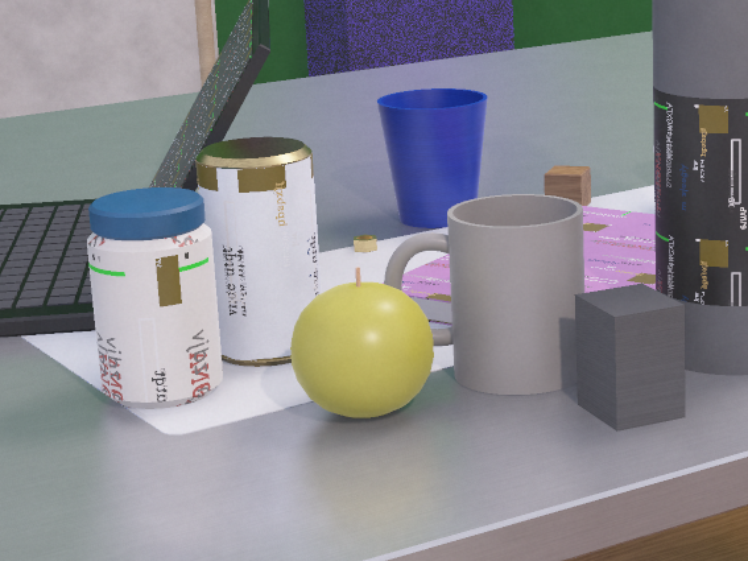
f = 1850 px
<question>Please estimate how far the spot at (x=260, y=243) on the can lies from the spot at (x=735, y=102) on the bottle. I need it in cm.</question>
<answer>27.6 centimeters.</answer>
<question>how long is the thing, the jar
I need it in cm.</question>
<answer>11.8 centimeters.</answer>
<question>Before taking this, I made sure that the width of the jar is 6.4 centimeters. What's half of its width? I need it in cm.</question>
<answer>3.2 centimeters.</answer>
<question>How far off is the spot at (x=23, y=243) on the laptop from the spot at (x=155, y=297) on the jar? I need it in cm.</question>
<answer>35.2 centimeters.</answer>
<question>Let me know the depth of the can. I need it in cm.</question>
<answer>103 centimeters.</answer>
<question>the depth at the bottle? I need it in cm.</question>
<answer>97.4 centimeters.</answer>
